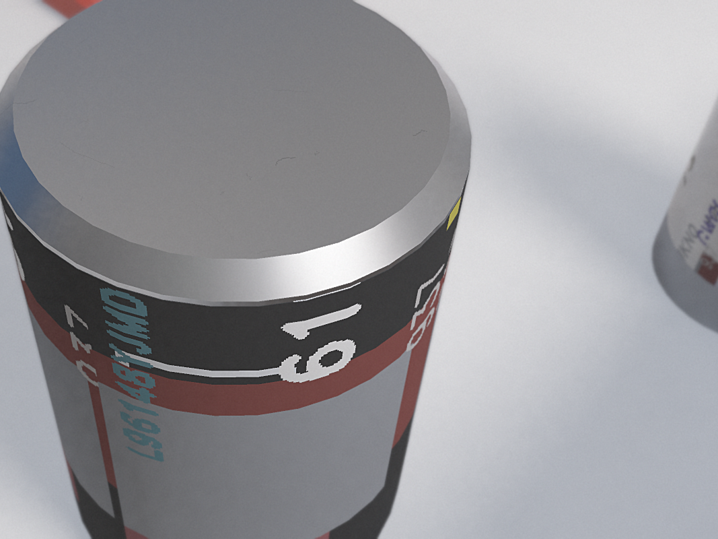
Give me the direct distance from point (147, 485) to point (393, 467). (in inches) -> 2
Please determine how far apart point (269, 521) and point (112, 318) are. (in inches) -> 2.3
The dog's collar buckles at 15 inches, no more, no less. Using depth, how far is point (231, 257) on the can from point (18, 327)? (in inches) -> 5.7
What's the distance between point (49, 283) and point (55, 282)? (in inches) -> 0.1
